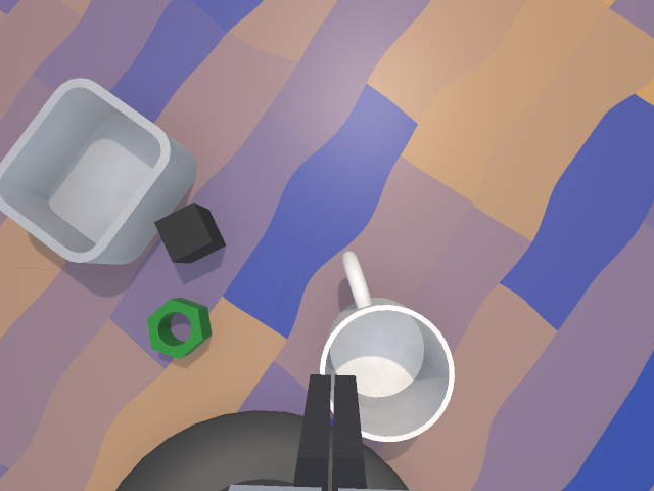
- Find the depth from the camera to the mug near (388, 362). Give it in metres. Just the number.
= 0.294
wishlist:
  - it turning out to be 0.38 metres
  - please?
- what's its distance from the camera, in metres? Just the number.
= 0.294
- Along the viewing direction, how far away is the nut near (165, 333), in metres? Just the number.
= 0.296
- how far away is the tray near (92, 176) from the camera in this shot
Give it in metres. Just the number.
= 0.317
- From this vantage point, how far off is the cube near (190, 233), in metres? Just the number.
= 0.28
